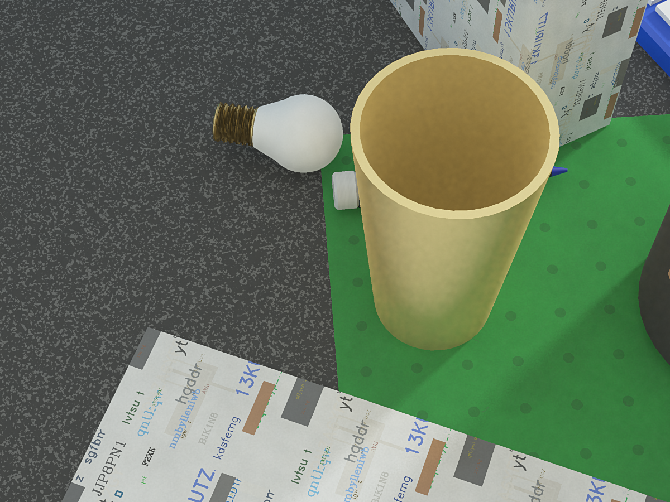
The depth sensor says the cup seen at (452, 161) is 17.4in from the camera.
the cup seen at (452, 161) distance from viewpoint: 17.4in
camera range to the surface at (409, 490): 17.4in
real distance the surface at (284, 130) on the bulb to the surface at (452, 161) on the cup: 3in
